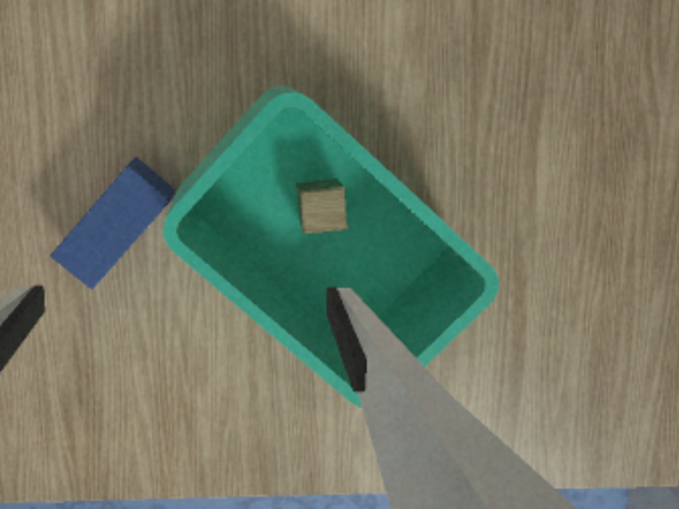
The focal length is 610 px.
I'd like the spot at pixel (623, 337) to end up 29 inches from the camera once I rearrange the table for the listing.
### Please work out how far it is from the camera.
18.6 inches

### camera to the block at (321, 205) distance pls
14.8 inches

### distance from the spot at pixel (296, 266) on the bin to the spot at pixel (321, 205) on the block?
2.2 inches

